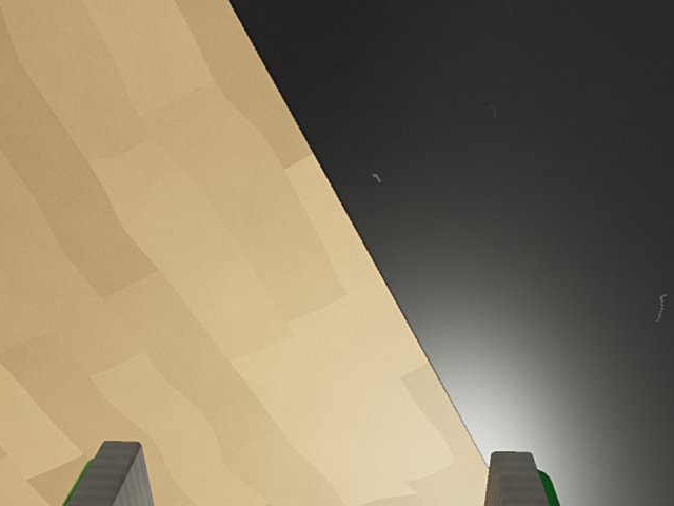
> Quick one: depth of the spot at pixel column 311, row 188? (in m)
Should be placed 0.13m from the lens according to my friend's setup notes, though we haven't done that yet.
around 0.146m
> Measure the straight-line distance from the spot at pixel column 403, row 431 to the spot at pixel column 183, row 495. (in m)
around 0.075m
